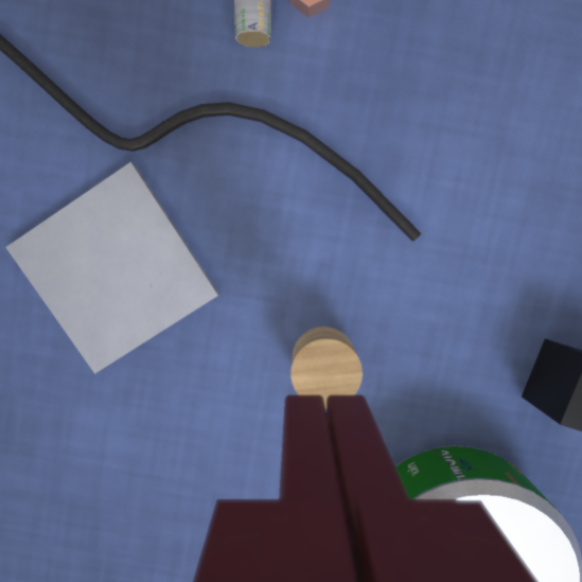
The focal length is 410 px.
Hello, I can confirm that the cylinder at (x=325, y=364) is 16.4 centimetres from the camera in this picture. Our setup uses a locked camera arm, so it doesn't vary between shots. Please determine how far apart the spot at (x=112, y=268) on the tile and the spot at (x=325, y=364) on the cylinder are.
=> 10.2 centimetres
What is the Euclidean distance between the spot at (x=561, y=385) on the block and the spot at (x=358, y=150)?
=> 12.7 centimetres
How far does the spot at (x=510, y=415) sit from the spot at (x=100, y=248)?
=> 20 centimetres
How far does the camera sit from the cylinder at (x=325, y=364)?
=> 16.4 centimetres
